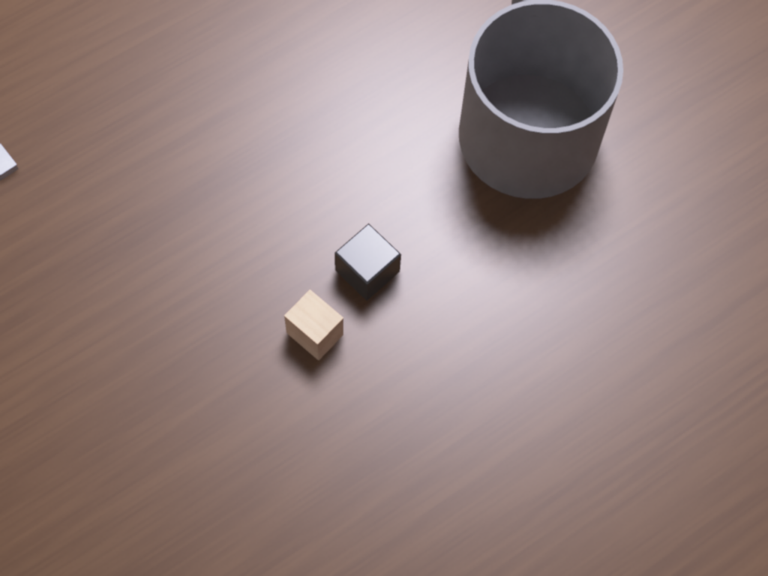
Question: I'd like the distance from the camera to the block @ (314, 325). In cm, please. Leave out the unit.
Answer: 80

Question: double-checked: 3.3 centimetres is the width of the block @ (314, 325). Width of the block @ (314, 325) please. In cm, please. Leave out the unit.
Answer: 3.3

